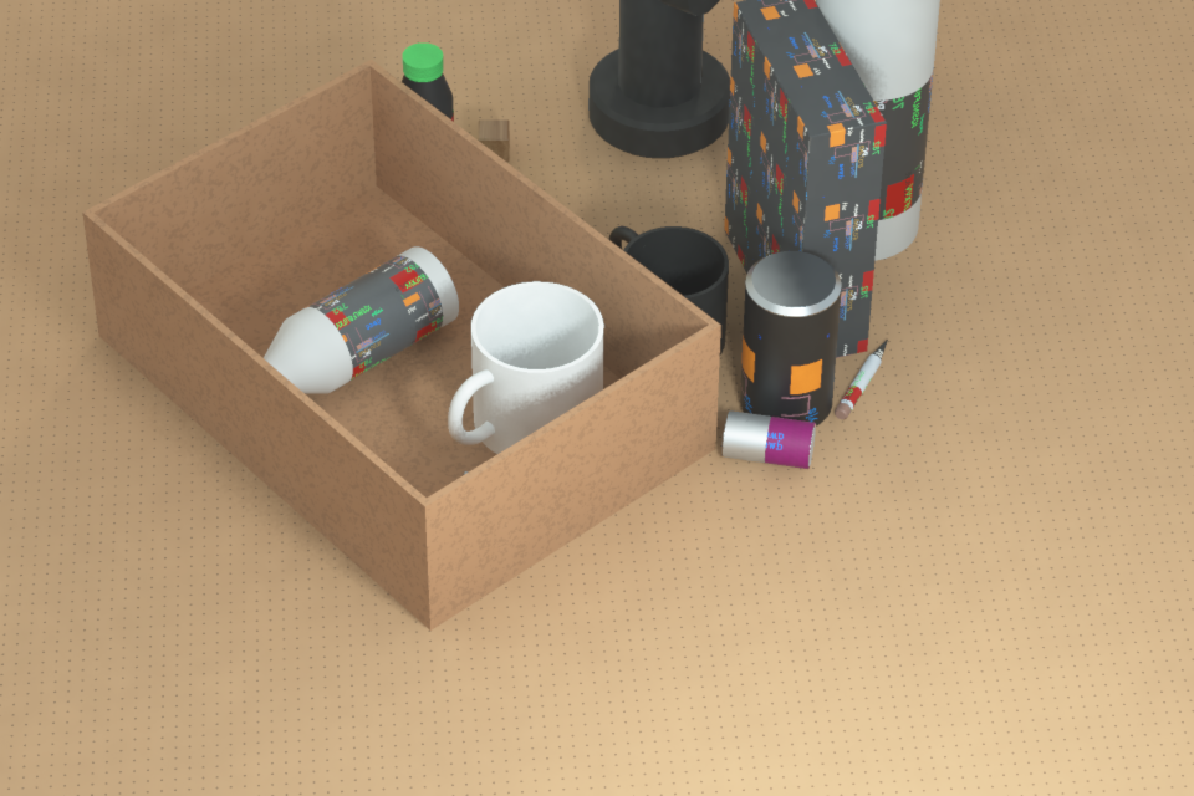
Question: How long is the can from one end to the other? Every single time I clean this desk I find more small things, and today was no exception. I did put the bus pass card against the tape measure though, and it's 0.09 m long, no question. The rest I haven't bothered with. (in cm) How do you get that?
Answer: Depth ≈ 239.4 cm
Endpoints: (783, 417), (795, 252)
Size in the image = sqrt((795 - 783)^2 + (417 - 252)^2) = 165 px
Focal length ≈ 3430 px
Actual size = depth * size in the image / focal length = 239.4 * 165 / 3430 = 11.5 cm
